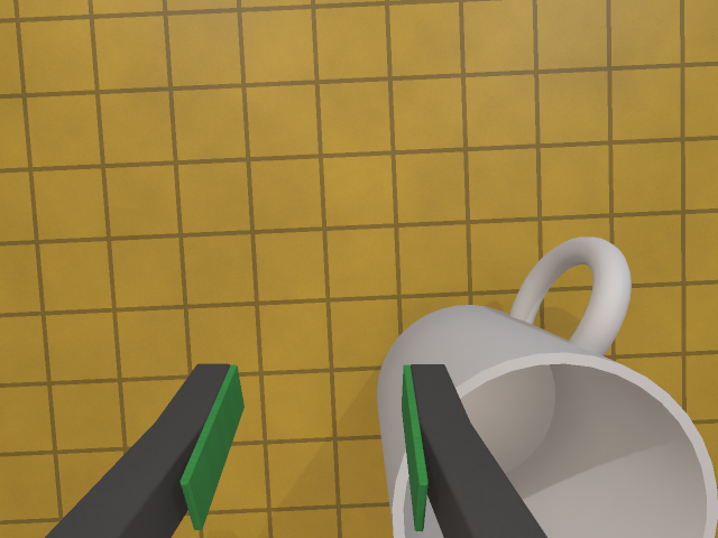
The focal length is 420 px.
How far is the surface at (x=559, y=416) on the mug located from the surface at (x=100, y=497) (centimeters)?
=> About 18.6 cm
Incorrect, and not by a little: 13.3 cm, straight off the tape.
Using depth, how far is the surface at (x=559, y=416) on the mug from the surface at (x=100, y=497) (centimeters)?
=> 13.3 cm
